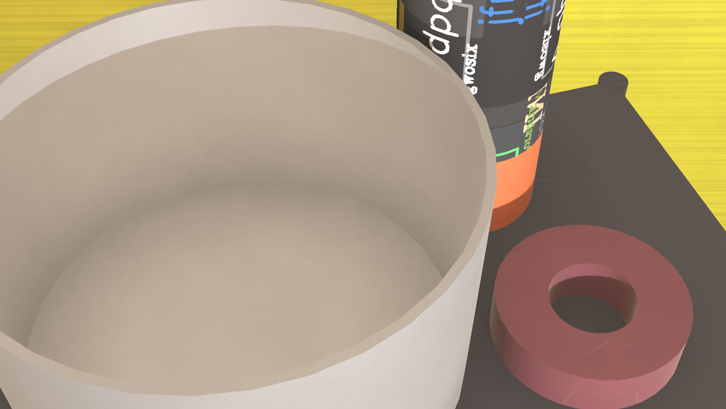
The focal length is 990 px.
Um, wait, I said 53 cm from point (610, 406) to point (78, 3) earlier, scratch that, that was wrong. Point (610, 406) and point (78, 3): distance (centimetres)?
Roughly 56.1 cm.

